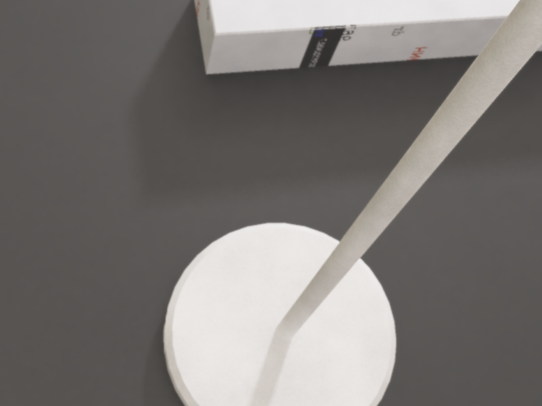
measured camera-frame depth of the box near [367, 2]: 45.4 cm
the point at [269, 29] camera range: 44 cm
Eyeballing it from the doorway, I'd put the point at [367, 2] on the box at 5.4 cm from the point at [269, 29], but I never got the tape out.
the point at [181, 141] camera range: 45.7 cm
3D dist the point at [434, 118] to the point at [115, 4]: 29.3 cm
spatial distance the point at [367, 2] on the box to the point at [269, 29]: 5 cm
